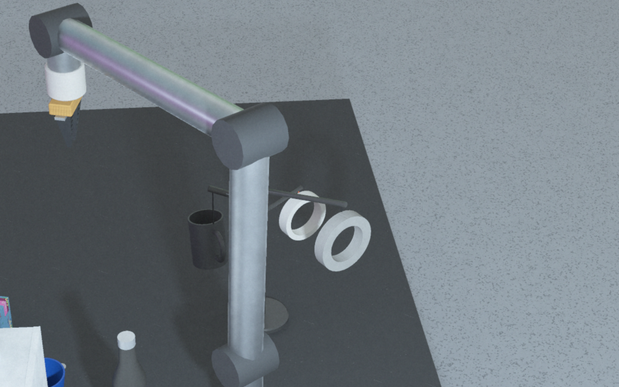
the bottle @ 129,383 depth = 7 ft
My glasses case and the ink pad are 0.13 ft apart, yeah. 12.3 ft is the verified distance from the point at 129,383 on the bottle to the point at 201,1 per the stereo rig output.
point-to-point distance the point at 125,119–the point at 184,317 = 2.9 ft
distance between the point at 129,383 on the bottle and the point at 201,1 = 12.3 ft
